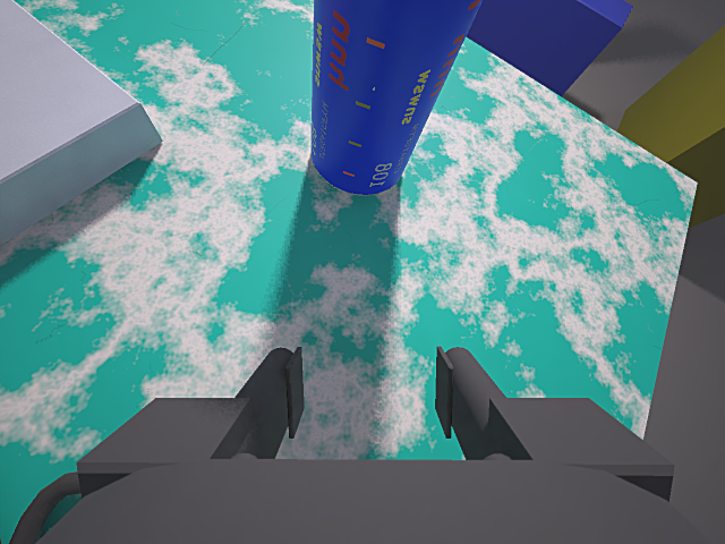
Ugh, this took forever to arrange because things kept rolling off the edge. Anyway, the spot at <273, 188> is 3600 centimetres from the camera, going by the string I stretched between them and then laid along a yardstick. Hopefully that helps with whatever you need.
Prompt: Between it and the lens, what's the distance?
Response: About 16 centimetres, going by the photo. Is 3600 centimetres a typo?

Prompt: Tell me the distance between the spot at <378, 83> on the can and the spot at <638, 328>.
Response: 19 centimetres.

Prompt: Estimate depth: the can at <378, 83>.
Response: 10 centimetres.

